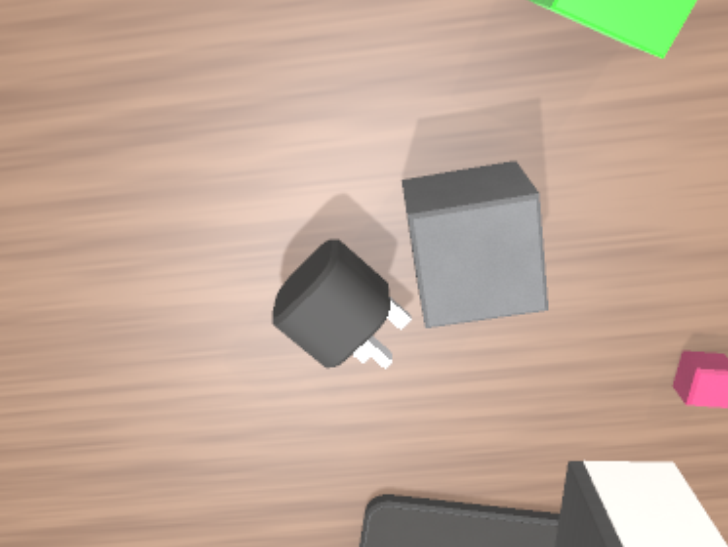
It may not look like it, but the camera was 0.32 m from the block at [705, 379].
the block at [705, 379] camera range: 0.32 m.
